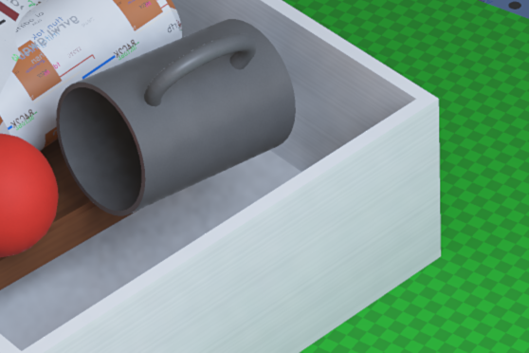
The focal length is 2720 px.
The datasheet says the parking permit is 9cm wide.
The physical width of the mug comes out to 8cm.
